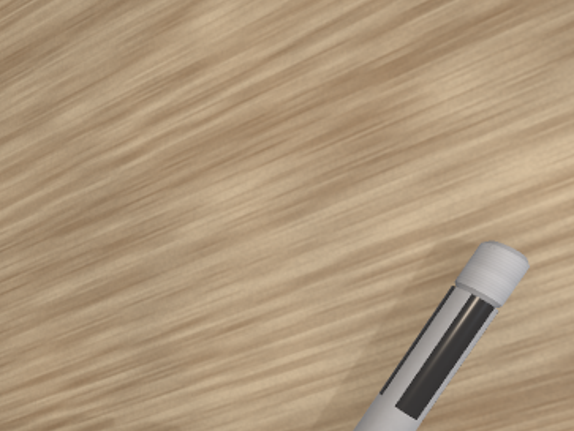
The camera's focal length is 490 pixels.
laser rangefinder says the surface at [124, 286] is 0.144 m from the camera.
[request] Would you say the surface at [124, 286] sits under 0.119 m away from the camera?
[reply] No
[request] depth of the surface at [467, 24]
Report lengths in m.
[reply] 0.146 m
